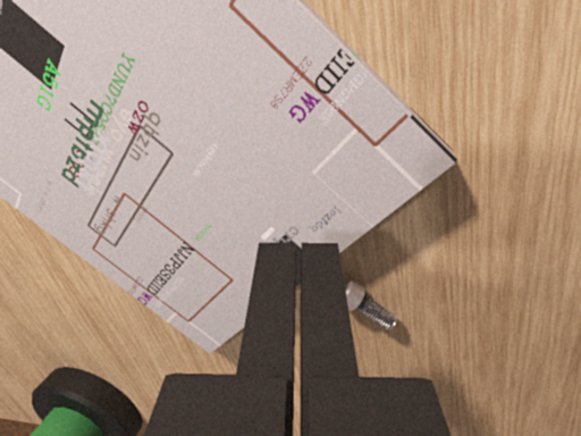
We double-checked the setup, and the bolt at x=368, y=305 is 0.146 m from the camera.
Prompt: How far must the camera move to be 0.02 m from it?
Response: 0.126 m

